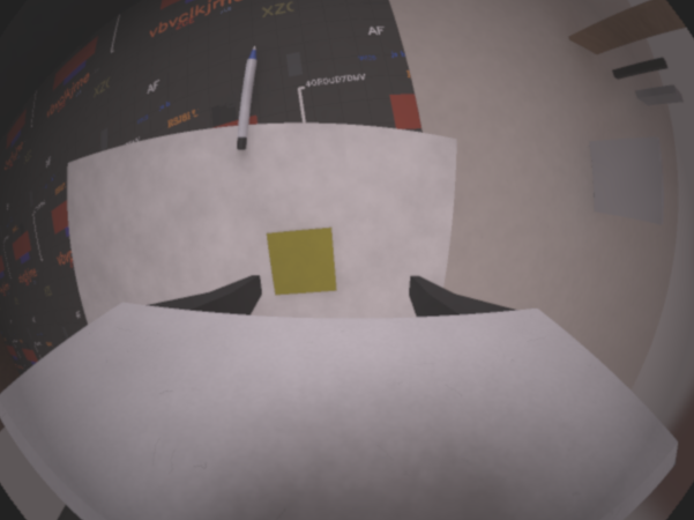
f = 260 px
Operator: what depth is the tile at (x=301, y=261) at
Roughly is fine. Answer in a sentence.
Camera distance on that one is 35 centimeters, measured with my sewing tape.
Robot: The z-distance from the camera to the tile at (x=301, y=261) is 35 centimeters.
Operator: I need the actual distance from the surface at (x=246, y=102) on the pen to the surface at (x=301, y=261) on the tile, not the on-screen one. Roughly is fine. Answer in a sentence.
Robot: As the crow flies, the surface at (x=246, y=102) on the pen to the surface at (x=301, y=261) on the tile is 24 centimeters.
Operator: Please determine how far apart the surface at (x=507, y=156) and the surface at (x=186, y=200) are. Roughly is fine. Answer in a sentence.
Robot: The surface at (x=507, y=156) and the surface at (x=186, y=200) are 167 centimeters apart.
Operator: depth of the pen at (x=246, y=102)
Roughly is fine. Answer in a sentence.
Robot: In camera coordinates, the pen at (x=246, y=102) has a depth of 28 centimeters.
